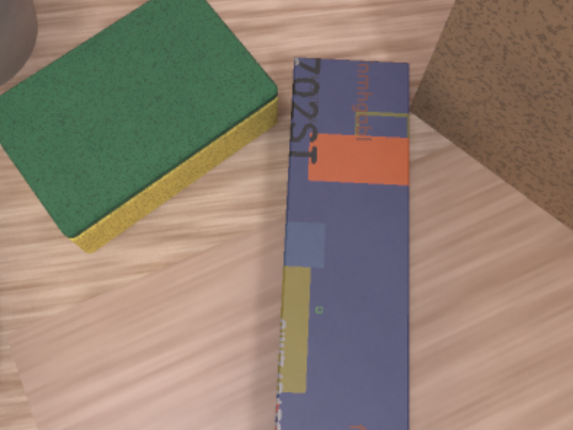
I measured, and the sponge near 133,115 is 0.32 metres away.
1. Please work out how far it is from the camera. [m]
0.32
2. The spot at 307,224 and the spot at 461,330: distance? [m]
0.09
